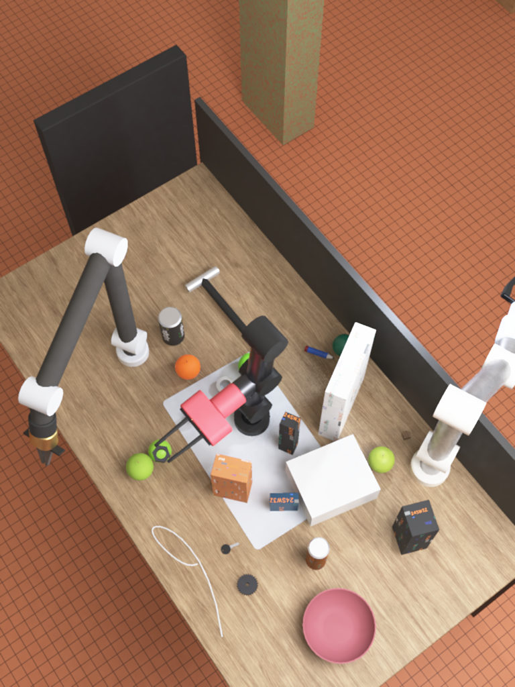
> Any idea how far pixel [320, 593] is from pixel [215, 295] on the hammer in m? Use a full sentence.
The Euclidean distance from pixel [215, 295] on the hammer to pixel [320, 593] measures 0.91 m.
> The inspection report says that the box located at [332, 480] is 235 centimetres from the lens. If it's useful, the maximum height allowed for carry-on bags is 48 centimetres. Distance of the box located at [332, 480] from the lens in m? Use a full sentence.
The distance from the camera to the box located at [332, 480] is 2.35 m.
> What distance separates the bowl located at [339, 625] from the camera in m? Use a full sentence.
Seen from the camera, the bowl located at [339, 625] lies at a depth of 2.27 m.
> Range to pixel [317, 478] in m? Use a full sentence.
Relative to the camera, pixel [317, 478] sits at a depth of 2.35 m.
